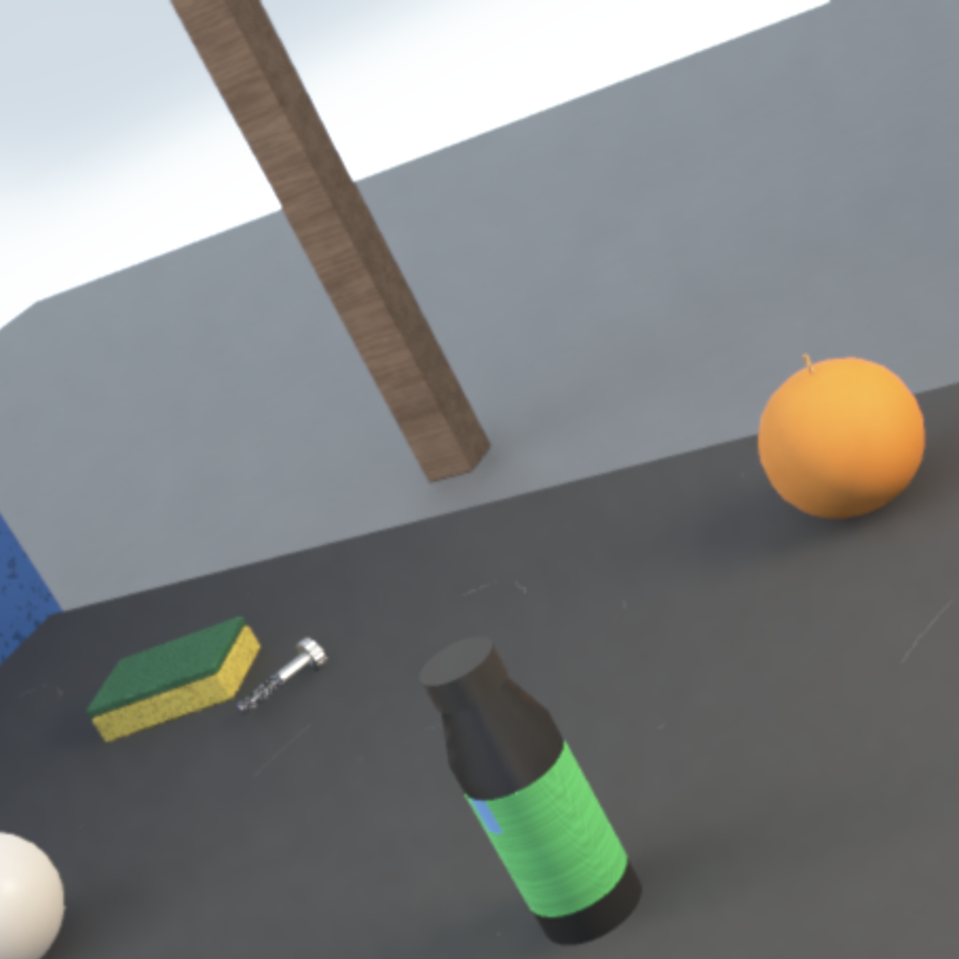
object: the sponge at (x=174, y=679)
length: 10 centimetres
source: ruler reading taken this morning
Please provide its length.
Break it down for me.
Real size = 10.0 cm (your figure)
No estimate is needed, so the answer is 10.0 cm.
